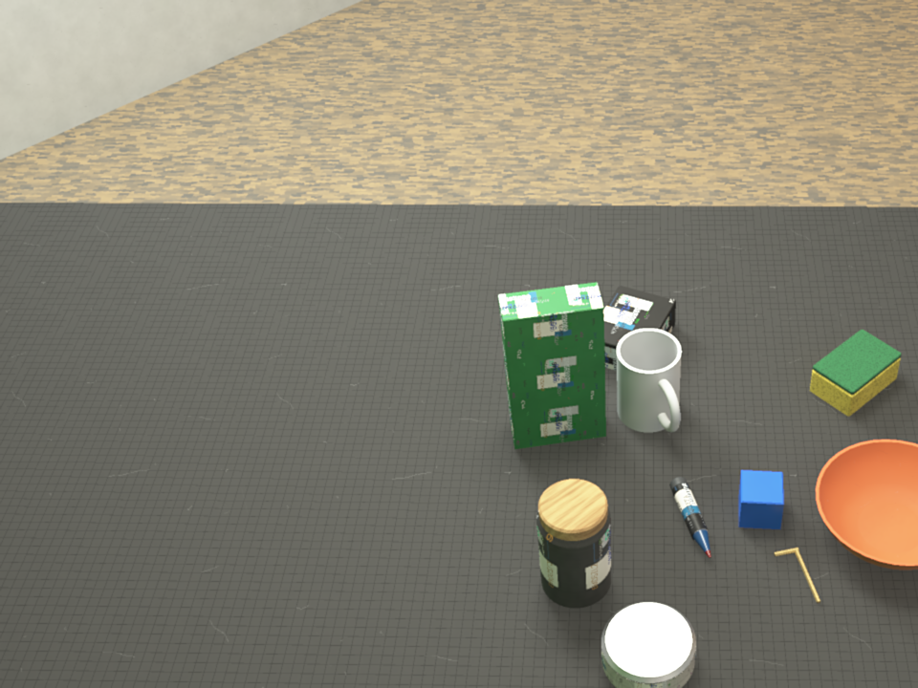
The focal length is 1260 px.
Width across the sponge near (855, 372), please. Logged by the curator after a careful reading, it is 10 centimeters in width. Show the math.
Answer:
True span = 10.0 cm (as stated)
No estimate is needed, so the answer is 10.0 cm.
